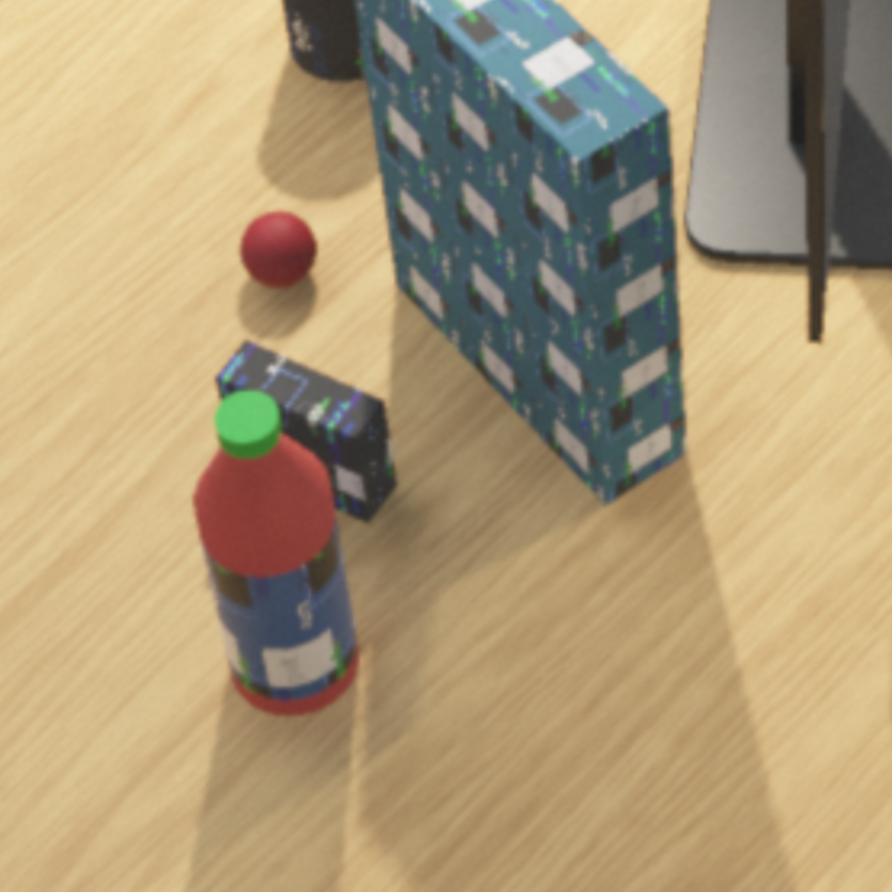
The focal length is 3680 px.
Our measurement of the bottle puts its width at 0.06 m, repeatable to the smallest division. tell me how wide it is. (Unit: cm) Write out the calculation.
Real size ≈ 6.0 cm (your figure)
Answer: 6.0 cm
